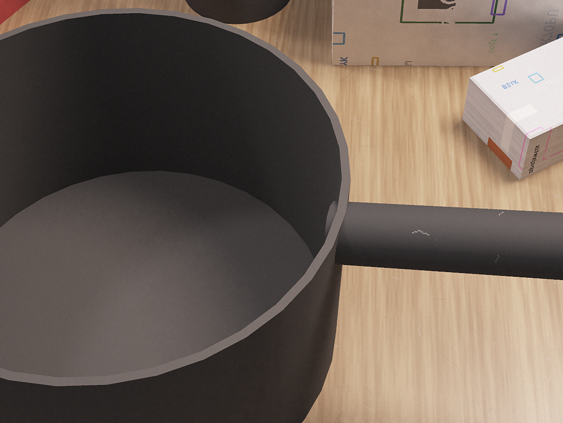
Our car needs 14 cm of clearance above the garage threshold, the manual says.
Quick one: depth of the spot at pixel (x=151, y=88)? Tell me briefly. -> The spot at pixel (x=151, y=88) sits about 45.3 cm away.
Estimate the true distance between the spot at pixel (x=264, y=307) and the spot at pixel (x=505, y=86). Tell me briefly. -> Somewhere around 15.1 cm.
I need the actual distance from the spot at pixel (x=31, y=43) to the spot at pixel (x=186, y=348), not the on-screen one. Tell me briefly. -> 13.6 cm
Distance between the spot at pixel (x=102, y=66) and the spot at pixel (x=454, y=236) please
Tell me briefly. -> I'd say 17.6 cm.
